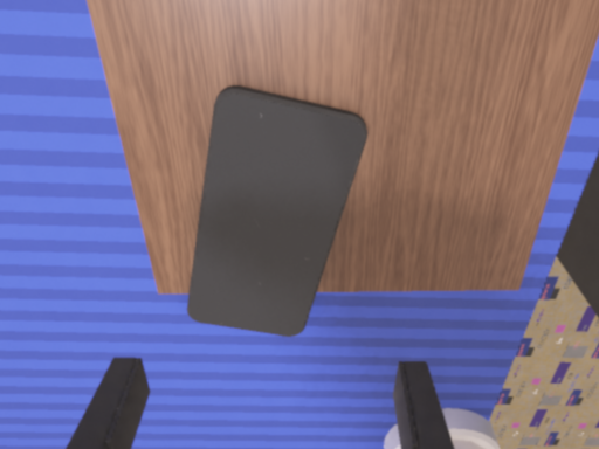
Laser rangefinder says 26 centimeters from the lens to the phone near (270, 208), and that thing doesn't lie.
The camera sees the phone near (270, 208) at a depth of 26 centimeters.
